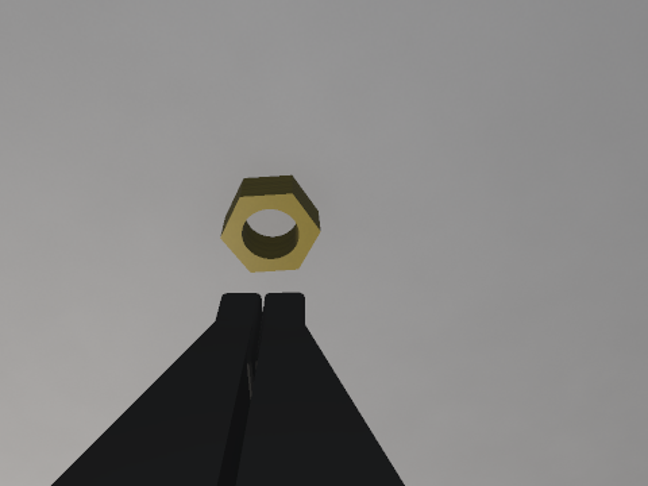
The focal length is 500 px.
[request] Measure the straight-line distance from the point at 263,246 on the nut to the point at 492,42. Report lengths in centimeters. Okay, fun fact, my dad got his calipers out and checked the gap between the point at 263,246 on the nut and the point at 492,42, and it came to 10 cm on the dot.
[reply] 10 cm, going by the figure you gave.
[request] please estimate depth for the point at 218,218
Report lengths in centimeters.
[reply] The depth is 18.1 cm.
